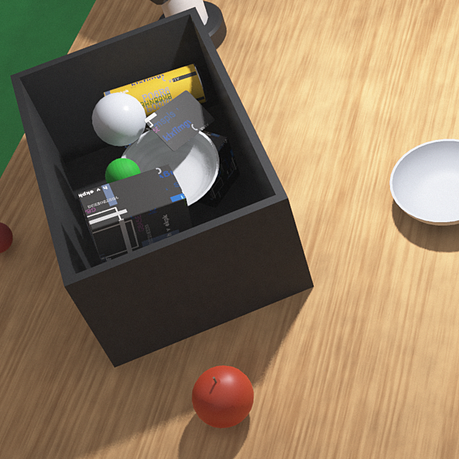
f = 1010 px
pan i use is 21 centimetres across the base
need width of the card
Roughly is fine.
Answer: 5 centimetres
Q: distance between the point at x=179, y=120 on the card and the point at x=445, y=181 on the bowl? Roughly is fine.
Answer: 35 centimetres
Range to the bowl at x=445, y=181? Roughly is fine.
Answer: 130 centimetres
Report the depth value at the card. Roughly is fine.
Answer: 127 centimetres
